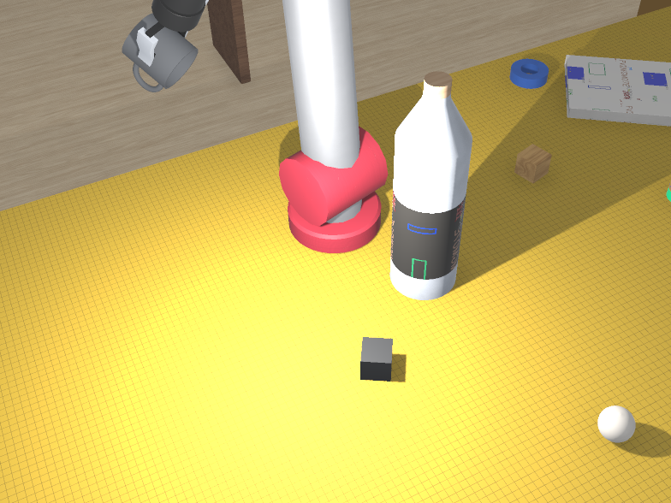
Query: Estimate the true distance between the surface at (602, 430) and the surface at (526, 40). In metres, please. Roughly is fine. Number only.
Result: 2.23
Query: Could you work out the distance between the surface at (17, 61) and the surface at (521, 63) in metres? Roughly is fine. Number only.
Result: 2.06
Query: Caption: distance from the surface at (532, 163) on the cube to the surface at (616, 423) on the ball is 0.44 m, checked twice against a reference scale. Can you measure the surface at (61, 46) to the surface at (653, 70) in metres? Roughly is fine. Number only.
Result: 2.18
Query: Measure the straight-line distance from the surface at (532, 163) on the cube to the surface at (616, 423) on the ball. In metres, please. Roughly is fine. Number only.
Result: 0.44
